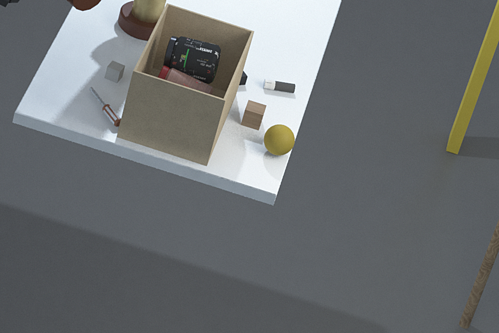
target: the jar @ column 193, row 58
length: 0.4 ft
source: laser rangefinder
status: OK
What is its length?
0.4 ft
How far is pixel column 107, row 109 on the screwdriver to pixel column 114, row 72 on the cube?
approx. 0.5 ft
